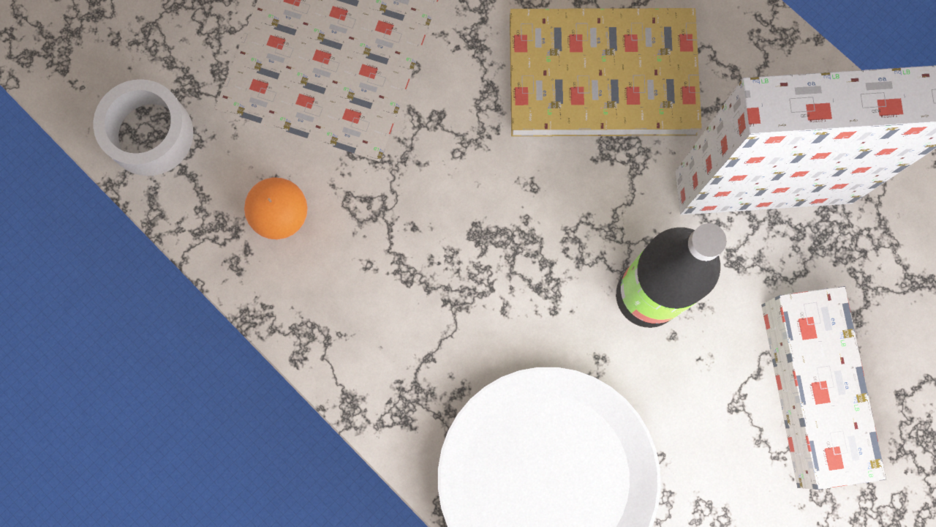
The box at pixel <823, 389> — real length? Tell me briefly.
close to 20.7 cm
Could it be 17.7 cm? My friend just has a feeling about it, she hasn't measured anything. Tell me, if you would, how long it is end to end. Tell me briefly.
Roughly 20.7 cm at its longest.
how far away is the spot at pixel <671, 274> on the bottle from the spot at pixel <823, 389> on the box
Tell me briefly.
~25.9 cm
